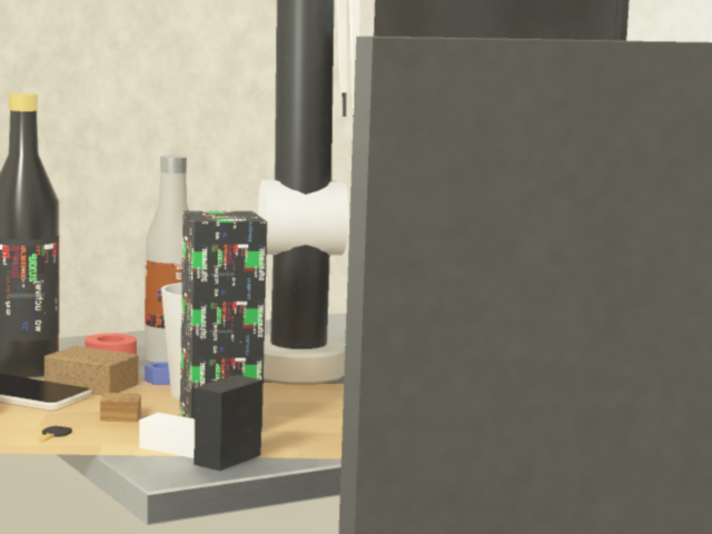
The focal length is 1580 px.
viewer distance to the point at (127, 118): 15 ft.
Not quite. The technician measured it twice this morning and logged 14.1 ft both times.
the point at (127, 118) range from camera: 14.1 ft.
